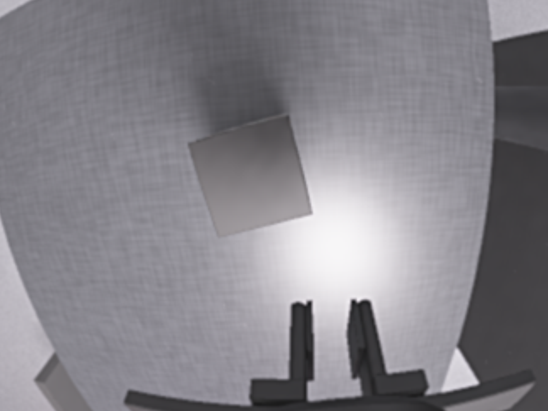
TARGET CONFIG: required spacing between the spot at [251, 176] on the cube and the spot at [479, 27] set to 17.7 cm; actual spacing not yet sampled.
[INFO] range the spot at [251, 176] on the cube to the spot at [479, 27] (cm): 23.6
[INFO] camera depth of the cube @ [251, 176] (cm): 18.8
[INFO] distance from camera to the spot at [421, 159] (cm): 24.2
